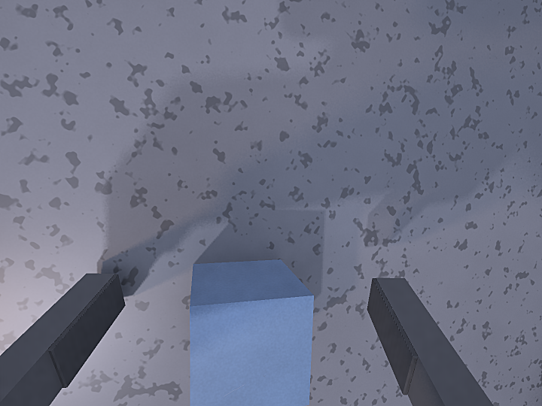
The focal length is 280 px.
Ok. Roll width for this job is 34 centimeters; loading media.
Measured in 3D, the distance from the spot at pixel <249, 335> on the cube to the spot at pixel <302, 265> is 5 centimeters.
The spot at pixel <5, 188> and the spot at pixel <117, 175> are 3 centimeters apart.
